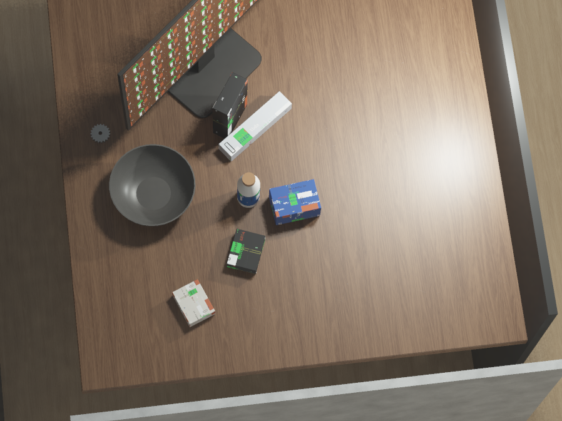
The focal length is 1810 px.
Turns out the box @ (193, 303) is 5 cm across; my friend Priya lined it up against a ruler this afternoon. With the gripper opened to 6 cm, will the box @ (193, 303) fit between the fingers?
yes
